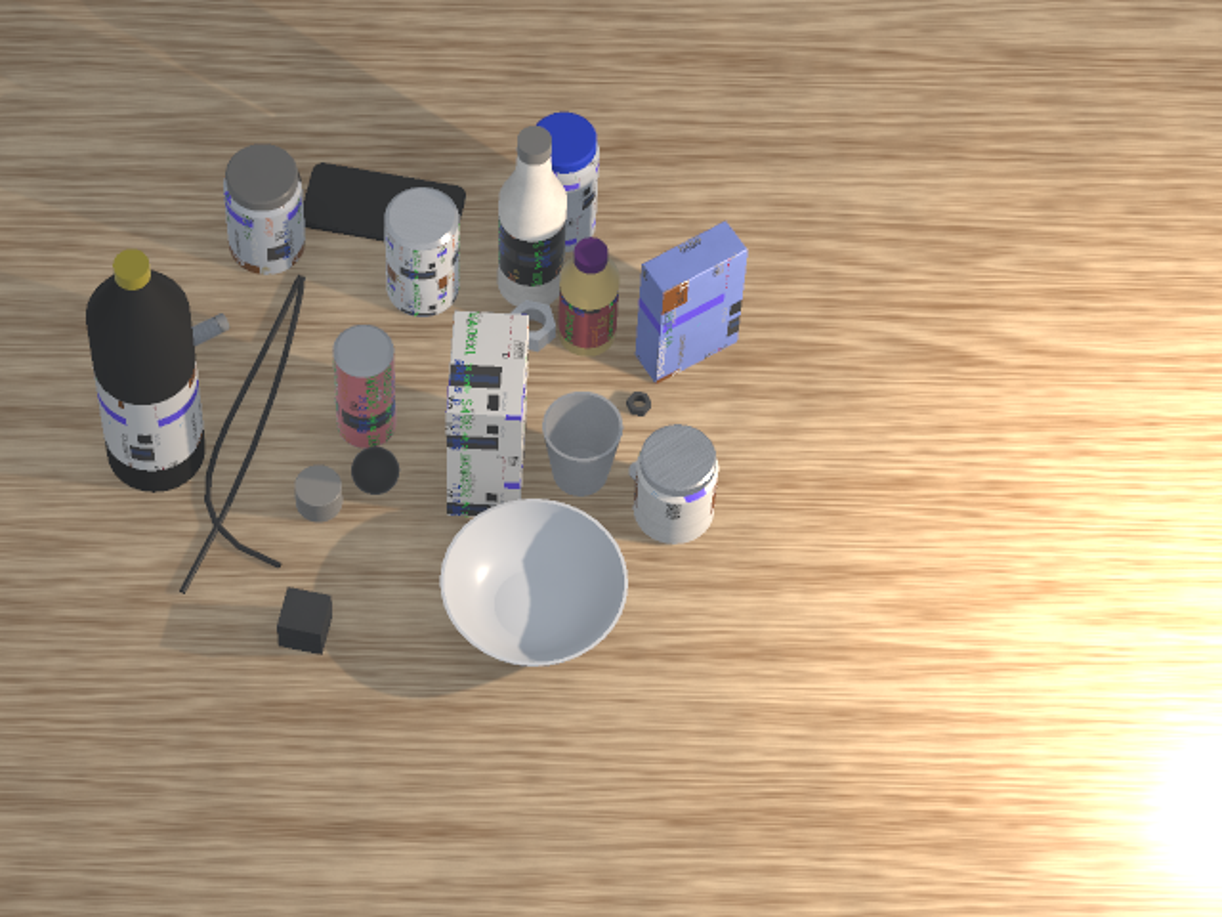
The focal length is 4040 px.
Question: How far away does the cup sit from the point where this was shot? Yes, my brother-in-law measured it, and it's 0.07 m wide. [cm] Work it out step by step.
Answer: Actual size = 7.0 cm (as stated)
Opposite edges: (547, 444), (617, 444)
Size in the image = 617 - 547 = 70 px
Distance from the camera = focal length * actual size / size in the image = 4040 * 7.0 / 70 = 404.0 cm
